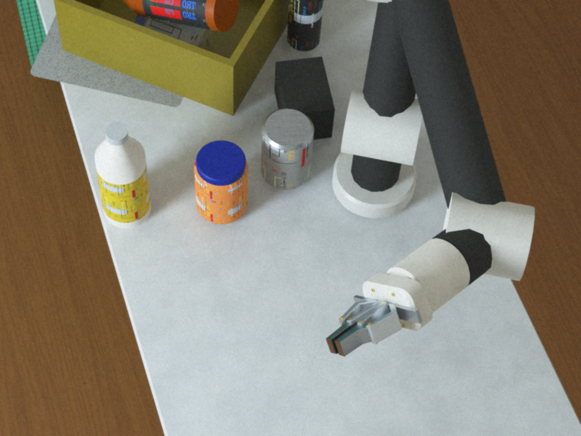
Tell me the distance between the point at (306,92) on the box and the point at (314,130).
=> approximately 0.06 m
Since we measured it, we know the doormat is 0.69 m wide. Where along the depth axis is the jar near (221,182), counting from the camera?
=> approximately 1.72 m
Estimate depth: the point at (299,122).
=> approximately 1.78 m
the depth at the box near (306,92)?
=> approximately 1.86 m
